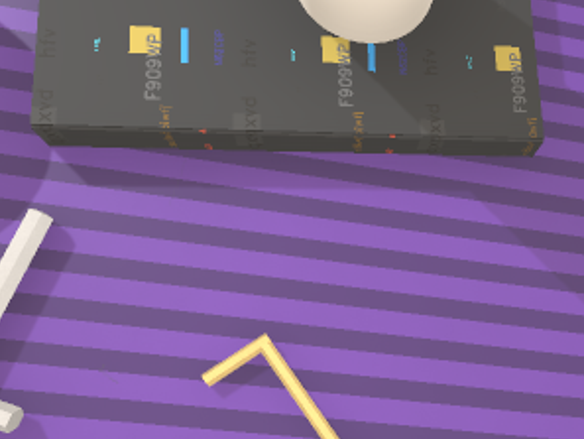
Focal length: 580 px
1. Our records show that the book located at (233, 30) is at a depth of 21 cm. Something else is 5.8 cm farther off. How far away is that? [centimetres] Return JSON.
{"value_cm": 26.8}
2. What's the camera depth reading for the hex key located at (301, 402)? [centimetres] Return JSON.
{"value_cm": 17.4}
